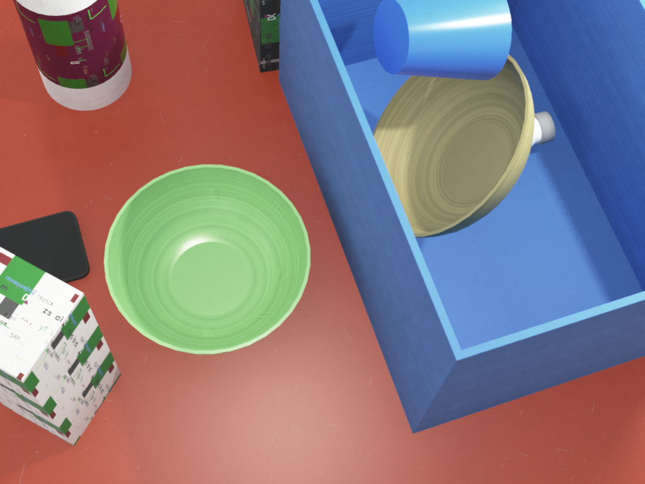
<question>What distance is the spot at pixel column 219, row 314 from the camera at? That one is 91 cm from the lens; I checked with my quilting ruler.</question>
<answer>91 cm.</answer>
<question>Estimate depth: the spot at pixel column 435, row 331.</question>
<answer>71.1 cm.</answer>
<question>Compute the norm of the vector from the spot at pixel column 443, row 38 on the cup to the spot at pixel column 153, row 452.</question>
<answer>42.1 cm.</answer>
